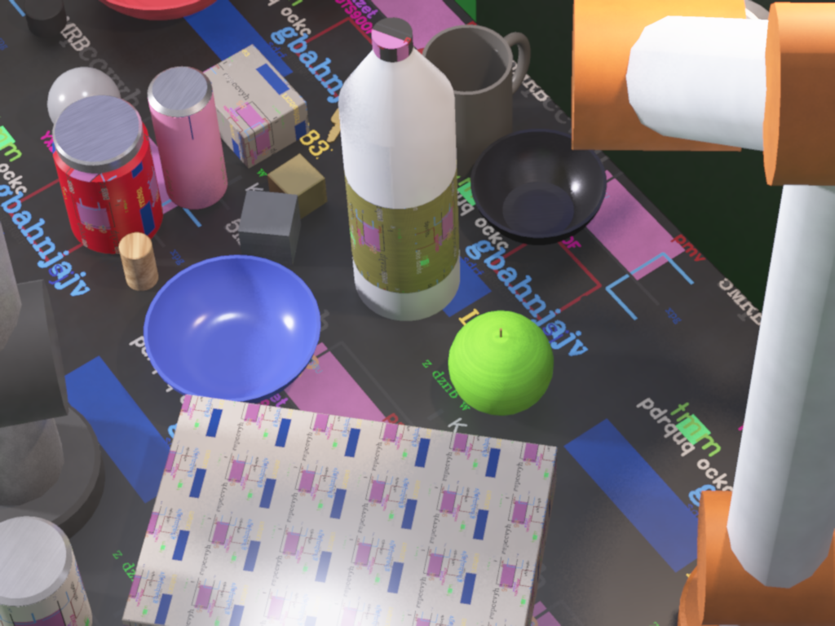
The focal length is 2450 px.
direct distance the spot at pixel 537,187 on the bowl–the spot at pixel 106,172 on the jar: 0.37 m.
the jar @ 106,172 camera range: 1.98 m.
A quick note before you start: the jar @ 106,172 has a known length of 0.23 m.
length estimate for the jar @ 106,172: 0.23 m.
